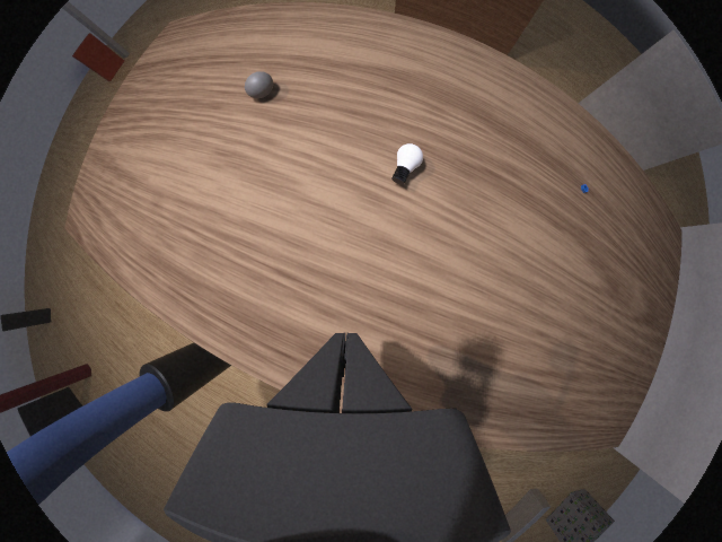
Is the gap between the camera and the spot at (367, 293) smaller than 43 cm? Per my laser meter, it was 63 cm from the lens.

nope

